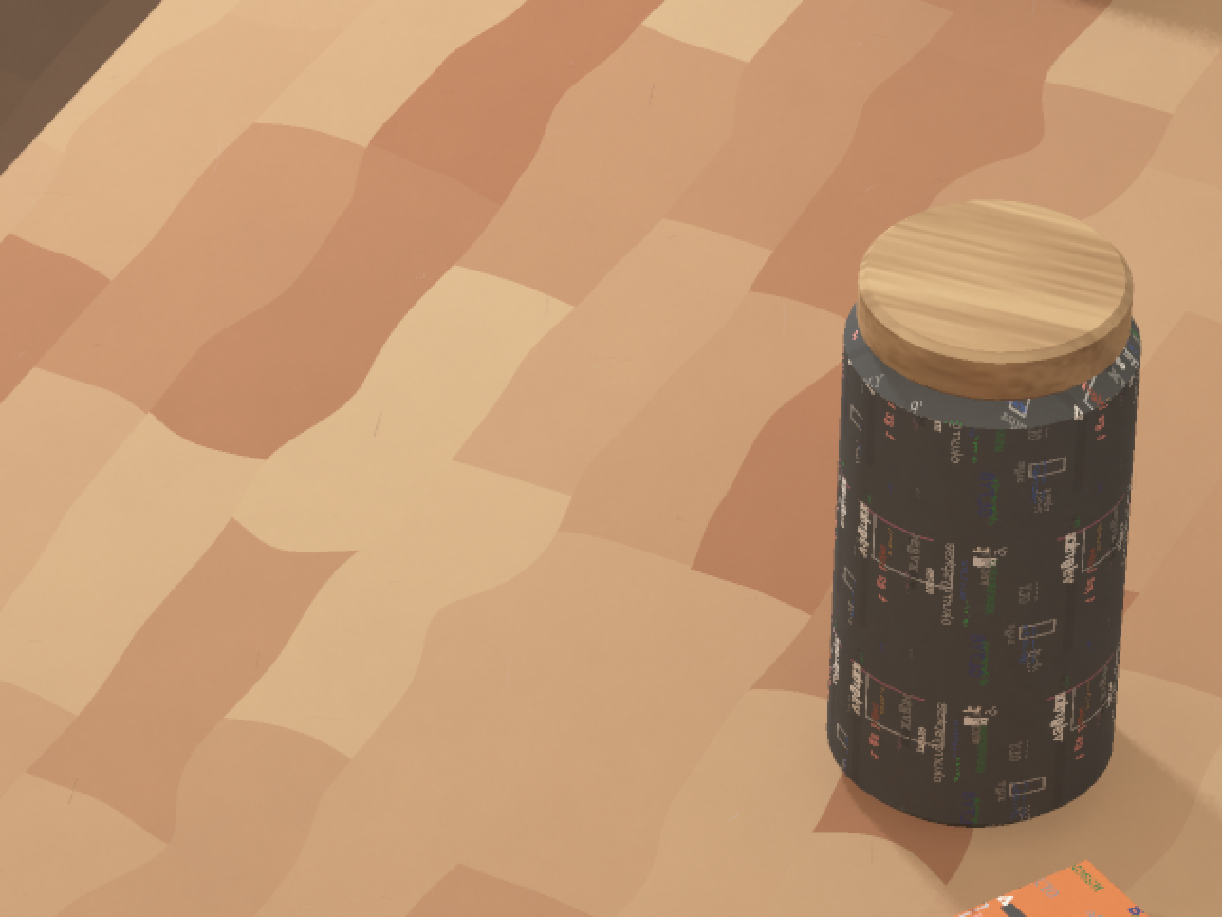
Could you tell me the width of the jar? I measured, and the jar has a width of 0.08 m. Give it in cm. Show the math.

Physical size ≈ 8.0 cm (from the question)
There's nothing to calculate: the width is 8.0 cm.
